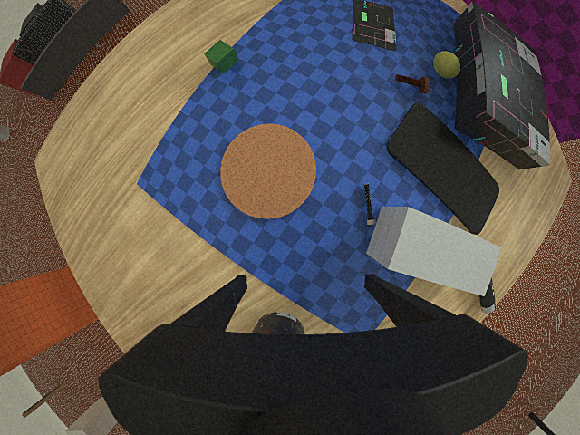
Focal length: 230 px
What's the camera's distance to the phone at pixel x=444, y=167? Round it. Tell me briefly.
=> 20 cm.
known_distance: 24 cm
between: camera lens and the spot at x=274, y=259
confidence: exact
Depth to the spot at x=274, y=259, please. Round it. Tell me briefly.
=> According to the information above, 24 cm.
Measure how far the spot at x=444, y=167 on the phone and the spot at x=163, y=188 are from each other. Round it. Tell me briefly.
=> Straight line: 32 cm.
